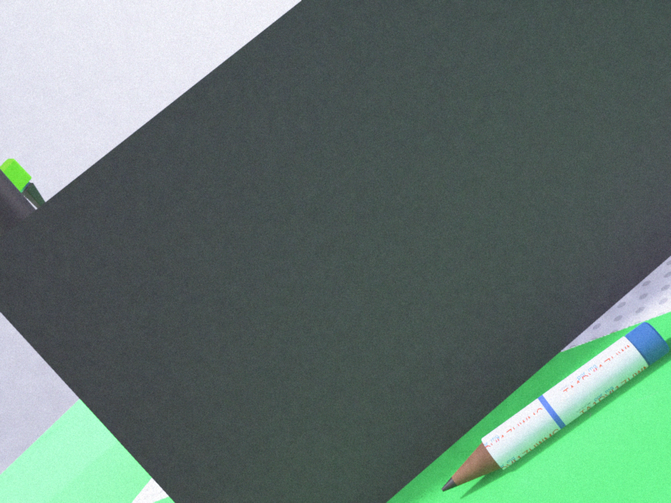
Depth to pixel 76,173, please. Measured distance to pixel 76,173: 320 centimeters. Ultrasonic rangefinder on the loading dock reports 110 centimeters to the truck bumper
320 centimeters from the camera.
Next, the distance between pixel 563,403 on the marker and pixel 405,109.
13.6 centimeters
